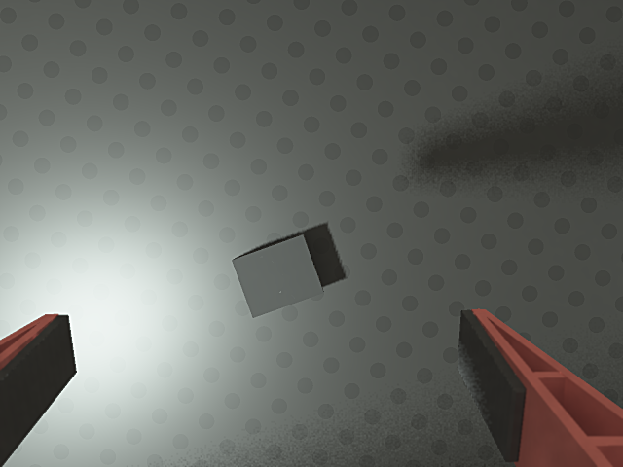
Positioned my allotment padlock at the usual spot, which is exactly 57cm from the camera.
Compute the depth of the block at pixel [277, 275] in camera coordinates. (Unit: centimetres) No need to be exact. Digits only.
27

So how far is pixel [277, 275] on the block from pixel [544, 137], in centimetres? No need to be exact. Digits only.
16

